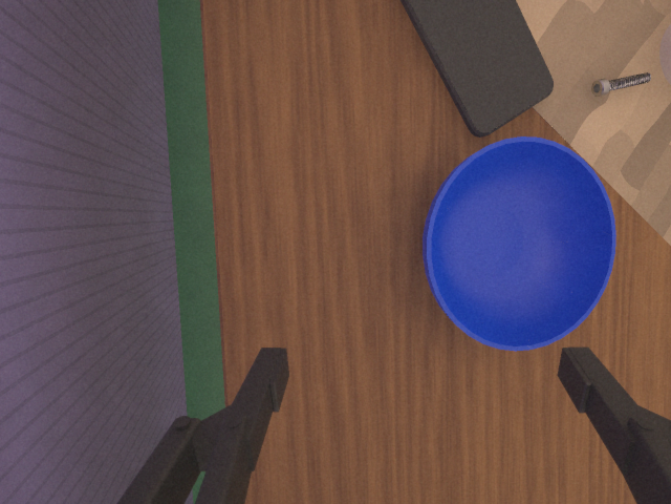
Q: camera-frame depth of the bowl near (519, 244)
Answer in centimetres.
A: 32.1
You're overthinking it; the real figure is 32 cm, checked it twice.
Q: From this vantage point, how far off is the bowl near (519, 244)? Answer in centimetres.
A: 32
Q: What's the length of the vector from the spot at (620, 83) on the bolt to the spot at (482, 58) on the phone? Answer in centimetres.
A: 11.5
